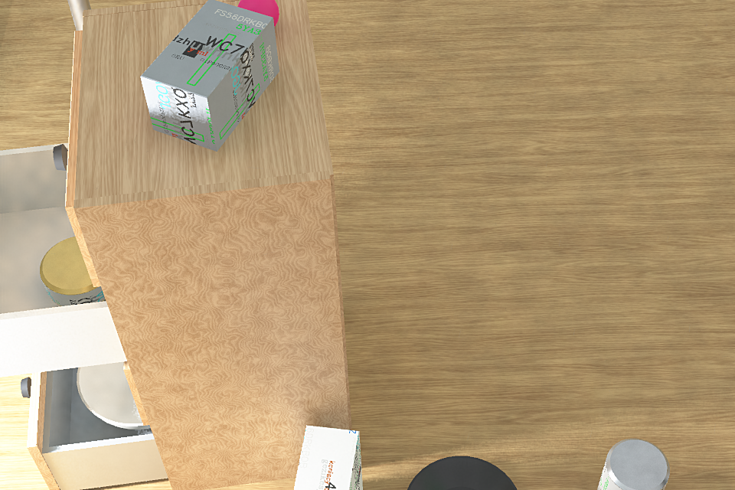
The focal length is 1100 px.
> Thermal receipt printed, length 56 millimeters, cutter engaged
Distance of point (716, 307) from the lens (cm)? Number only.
156.9
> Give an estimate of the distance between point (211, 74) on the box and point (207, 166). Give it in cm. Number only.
8.4
